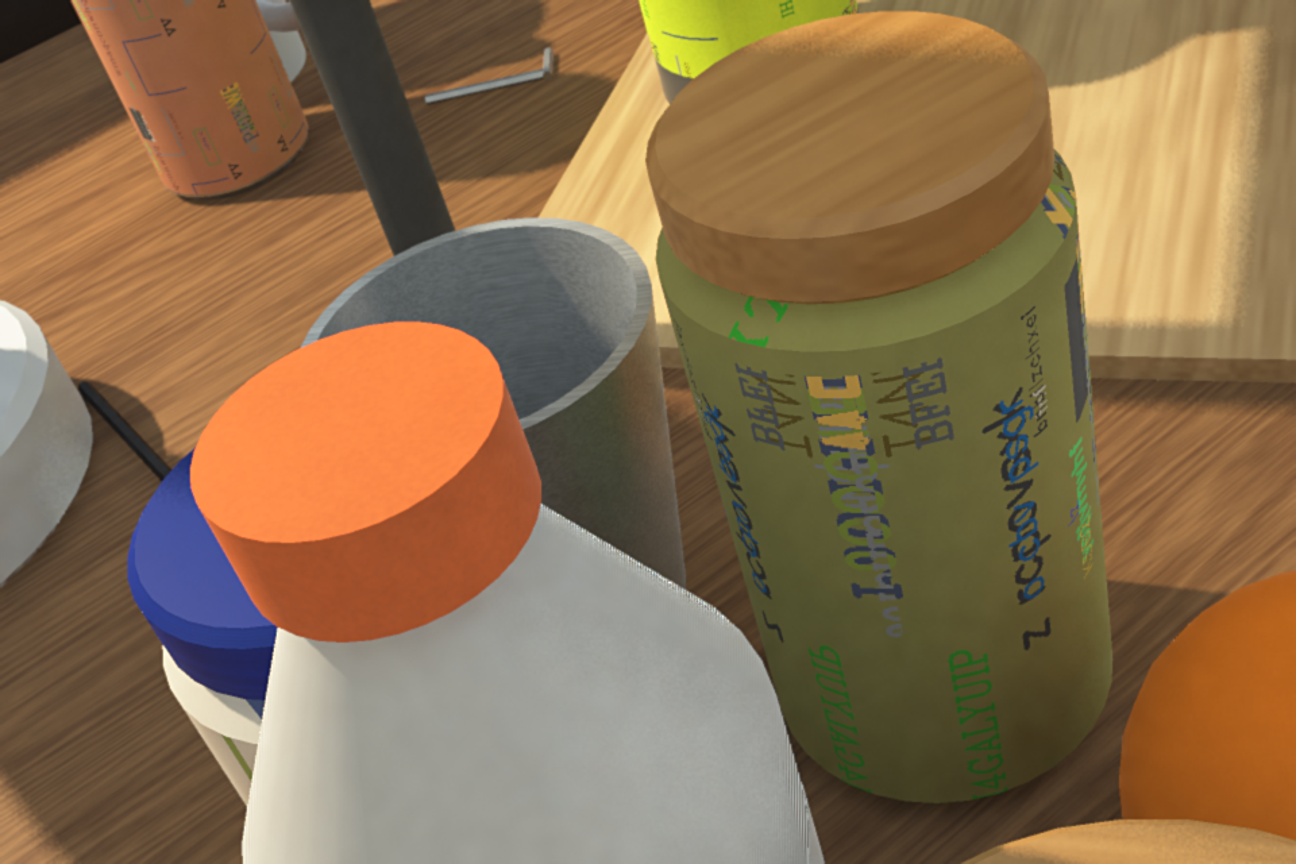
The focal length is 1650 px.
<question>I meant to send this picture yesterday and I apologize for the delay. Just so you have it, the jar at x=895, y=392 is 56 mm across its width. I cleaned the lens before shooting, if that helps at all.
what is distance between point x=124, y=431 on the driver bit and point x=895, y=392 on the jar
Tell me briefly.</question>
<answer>I get 256 mm.</answer>
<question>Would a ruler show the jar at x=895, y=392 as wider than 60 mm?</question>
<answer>no</answer>
